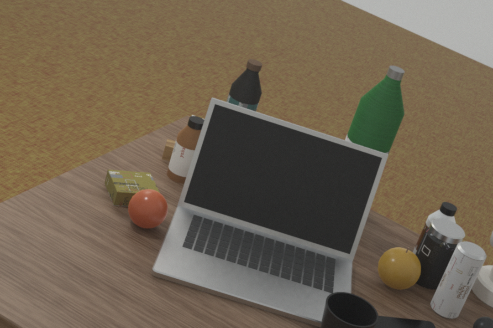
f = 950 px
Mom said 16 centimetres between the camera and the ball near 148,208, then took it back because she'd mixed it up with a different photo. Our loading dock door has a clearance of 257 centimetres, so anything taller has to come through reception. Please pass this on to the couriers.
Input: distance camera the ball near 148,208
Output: 157 centimetres
